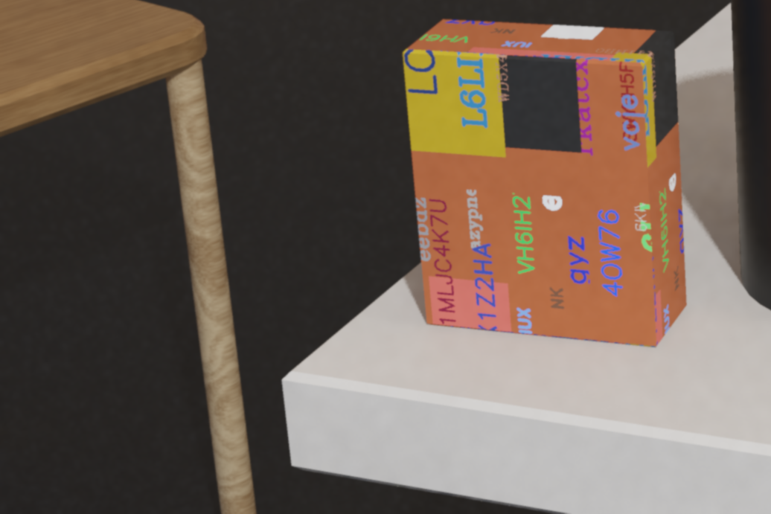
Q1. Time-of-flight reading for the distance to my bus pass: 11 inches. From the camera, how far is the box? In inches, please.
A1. 26.1 inches

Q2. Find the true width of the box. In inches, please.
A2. 2.8 inches

